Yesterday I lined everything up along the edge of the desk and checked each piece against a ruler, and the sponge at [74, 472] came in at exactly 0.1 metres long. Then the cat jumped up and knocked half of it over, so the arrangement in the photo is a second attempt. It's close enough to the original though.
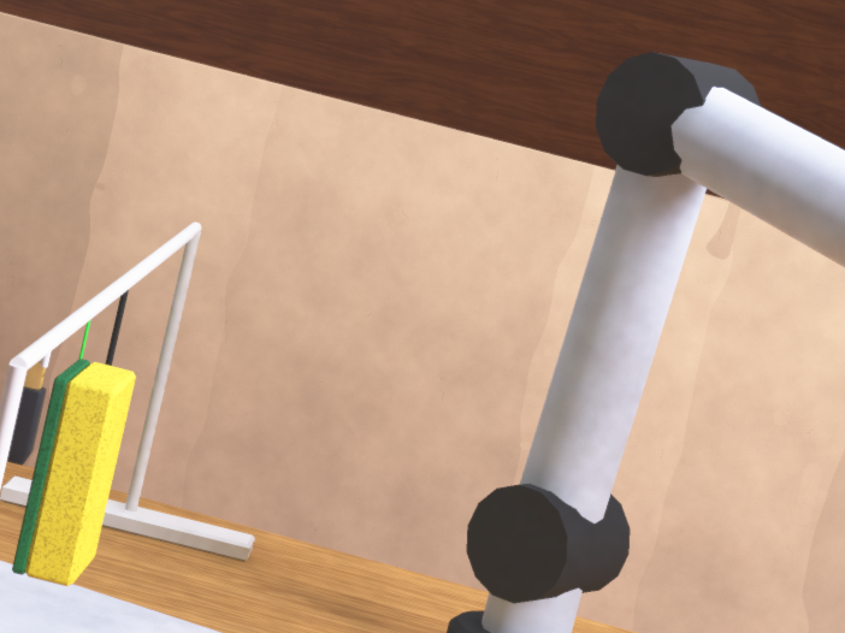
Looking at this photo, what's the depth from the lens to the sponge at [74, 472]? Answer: 1.2 metres
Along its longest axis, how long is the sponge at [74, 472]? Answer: 0.1 metres
